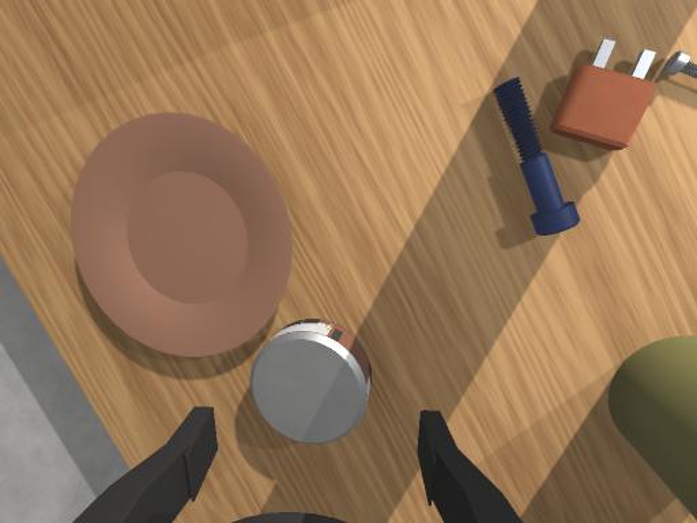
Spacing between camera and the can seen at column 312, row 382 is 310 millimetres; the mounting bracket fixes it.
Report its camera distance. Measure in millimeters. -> 310 millimetres
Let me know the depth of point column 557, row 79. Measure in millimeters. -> 277 millimetres
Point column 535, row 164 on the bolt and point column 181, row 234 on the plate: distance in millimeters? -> 316 millimetres
